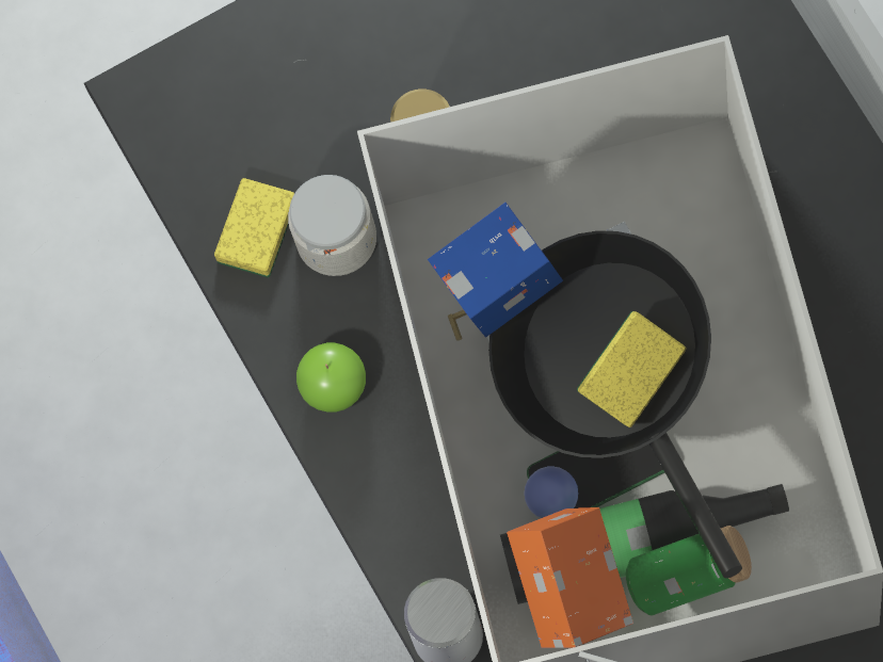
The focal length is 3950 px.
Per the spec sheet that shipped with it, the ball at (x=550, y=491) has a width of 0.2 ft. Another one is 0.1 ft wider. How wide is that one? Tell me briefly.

It works out to 0.3 ft.

